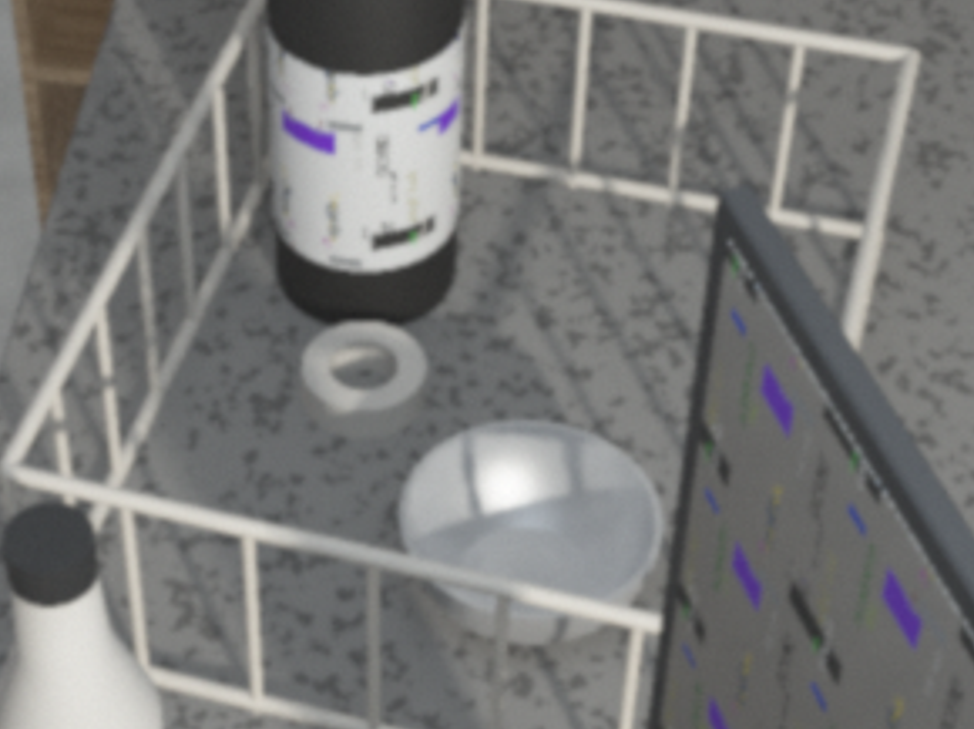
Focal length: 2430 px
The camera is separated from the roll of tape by 1095mm.
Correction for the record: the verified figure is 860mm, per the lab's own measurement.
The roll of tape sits 860mm from the camera.
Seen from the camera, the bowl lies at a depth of 831mm.
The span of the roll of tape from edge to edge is 43mm.
